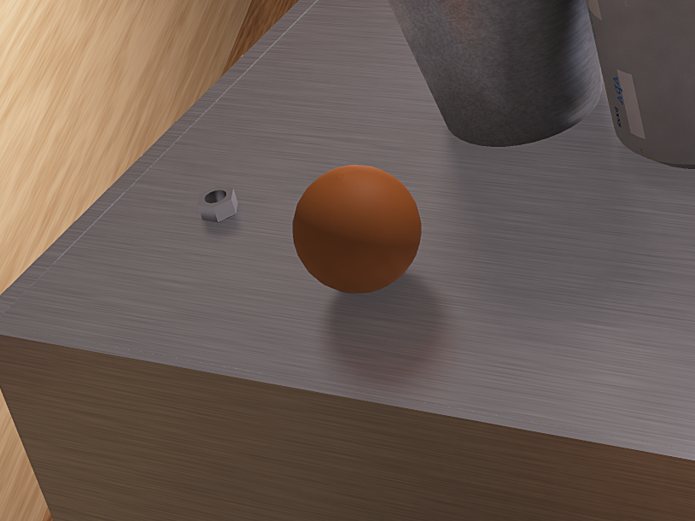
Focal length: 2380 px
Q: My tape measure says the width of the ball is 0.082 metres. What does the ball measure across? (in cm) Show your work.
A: Physical size ≈ 8.2 cm (as stated)
No estimate is needed, so the answer is 8.2 cm.
